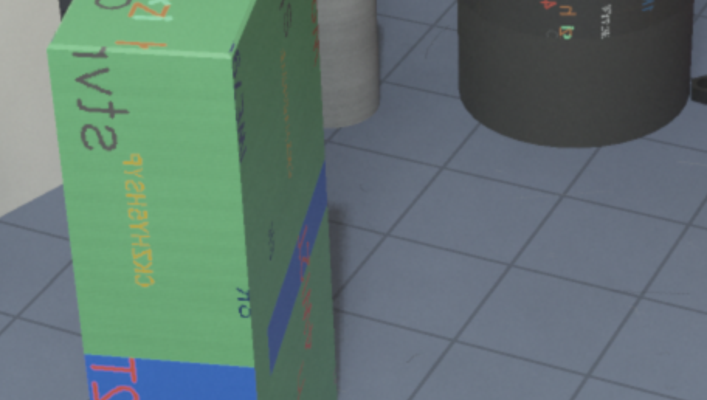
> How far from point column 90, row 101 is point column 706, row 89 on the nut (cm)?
roughly 32.6 centimetres
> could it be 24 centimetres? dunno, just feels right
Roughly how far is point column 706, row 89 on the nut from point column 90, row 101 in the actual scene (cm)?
About 32.6 centimetres apart.
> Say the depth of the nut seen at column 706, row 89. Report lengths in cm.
Estimated at 79.8 centimetres.
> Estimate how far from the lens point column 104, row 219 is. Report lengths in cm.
Estimated at 53.8 centimetres.
